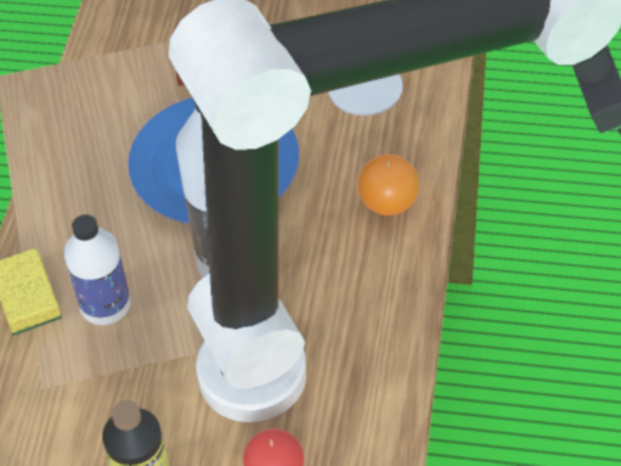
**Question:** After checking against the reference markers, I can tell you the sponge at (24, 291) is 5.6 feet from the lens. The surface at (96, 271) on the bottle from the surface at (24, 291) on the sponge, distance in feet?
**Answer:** 0.4

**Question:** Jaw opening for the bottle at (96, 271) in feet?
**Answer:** 0.2

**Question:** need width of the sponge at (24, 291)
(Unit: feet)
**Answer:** 0.2

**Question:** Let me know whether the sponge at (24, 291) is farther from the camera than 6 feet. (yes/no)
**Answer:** no

